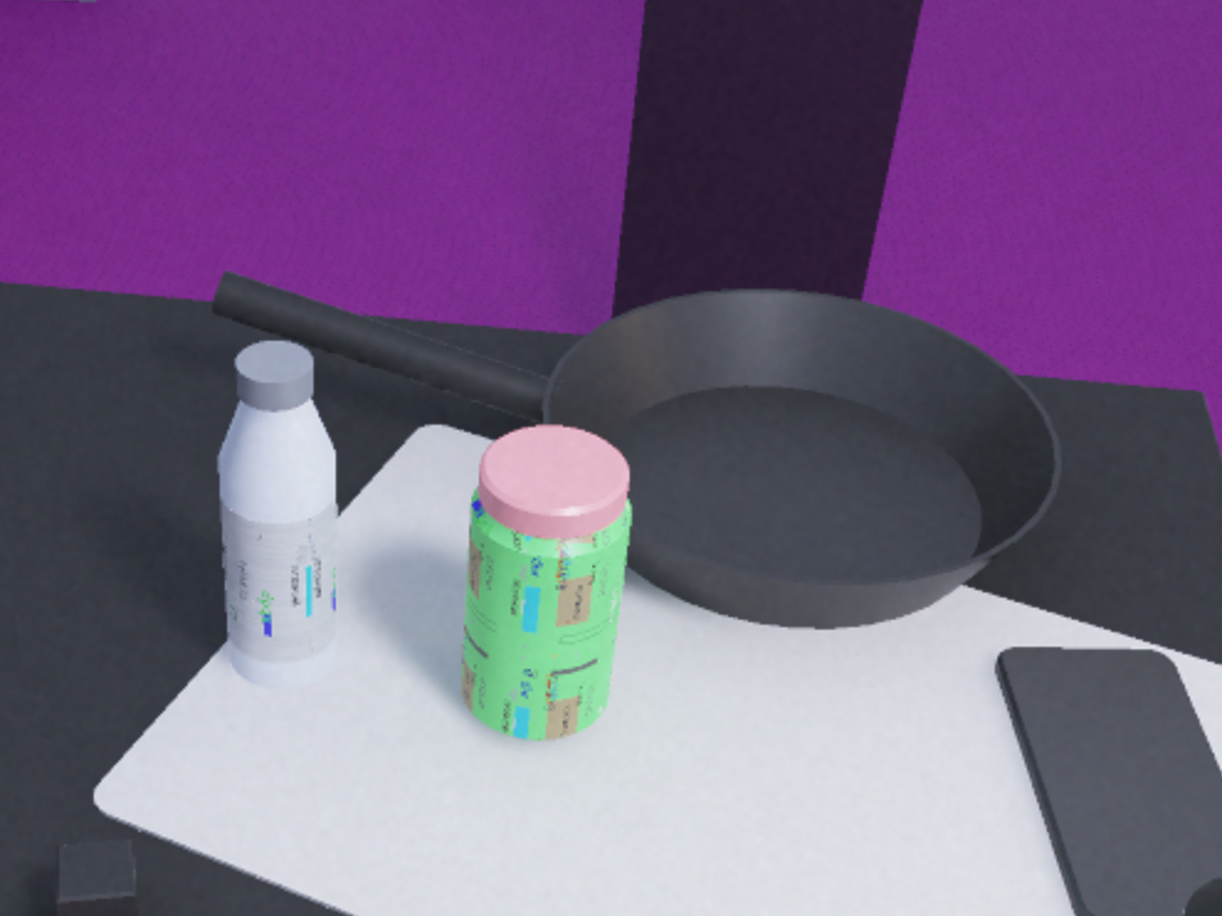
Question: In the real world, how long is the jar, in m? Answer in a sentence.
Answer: My estimate is 0.128 m.

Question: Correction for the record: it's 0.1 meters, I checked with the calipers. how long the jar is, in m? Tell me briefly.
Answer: 0.1 m.

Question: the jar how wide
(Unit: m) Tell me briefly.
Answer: 0.047 m wide.

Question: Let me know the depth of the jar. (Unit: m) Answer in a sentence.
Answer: It's 0.585 m away.

